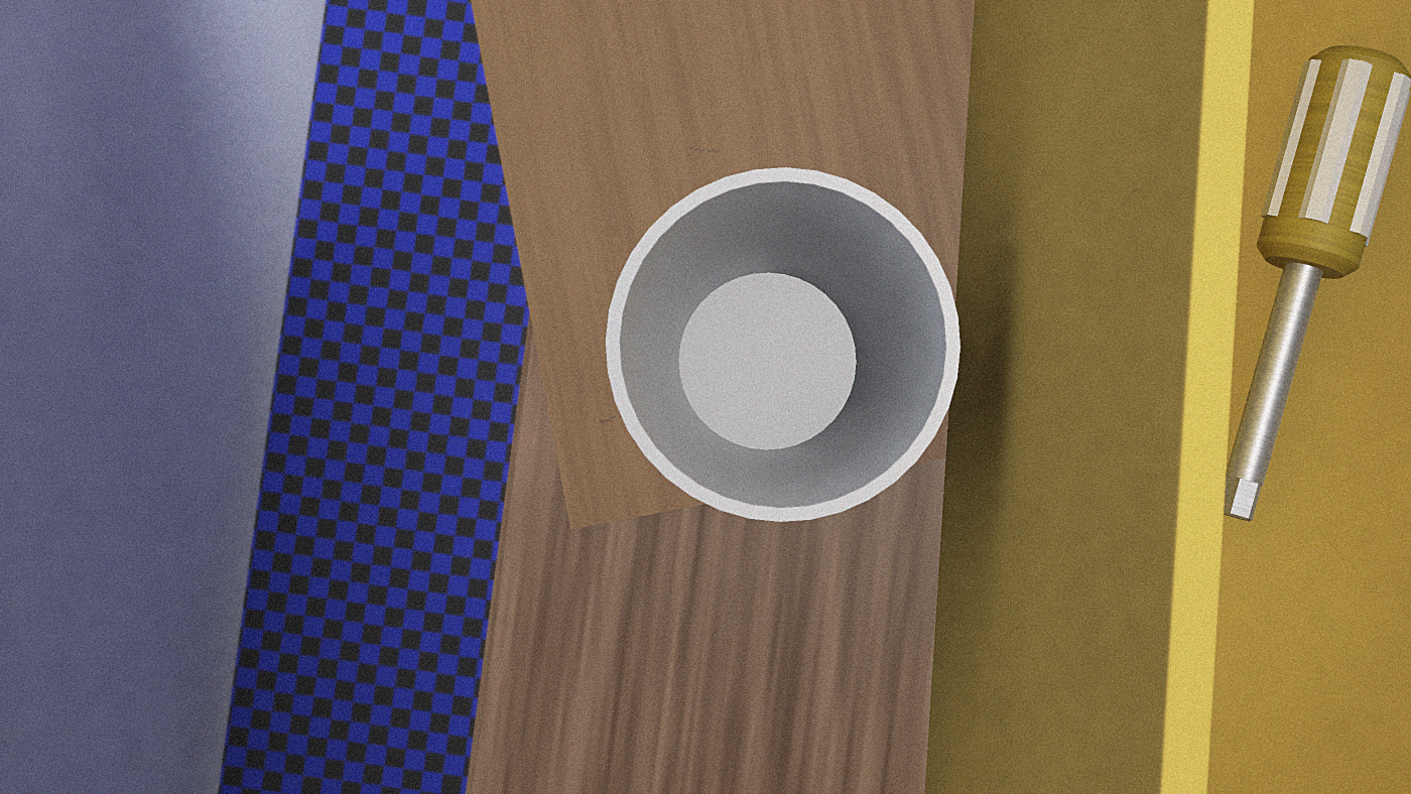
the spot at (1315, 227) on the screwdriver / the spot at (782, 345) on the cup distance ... 6 inches.
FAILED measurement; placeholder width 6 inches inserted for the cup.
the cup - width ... 3 inches.
